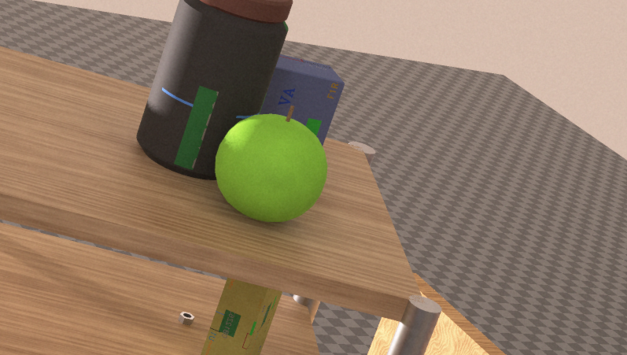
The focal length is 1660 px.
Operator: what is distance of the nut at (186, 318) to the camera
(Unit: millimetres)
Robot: 1180 mm.
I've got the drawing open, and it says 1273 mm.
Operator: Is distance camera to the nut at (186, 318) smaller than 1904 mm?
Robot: Yes.
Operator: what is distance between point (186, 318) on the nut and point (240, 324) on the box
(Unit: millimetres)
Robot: 108 mm.
